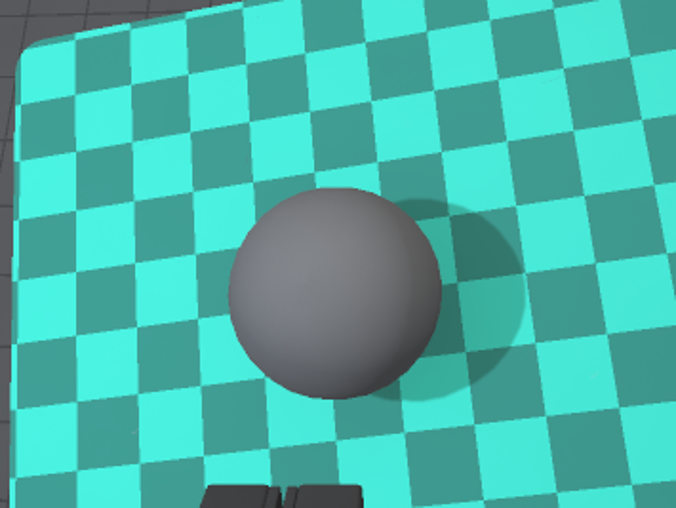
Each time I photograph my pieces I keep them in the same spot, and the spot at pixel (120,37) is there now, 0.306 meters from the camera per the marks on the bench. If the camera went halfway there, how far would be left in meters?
0.153 meters
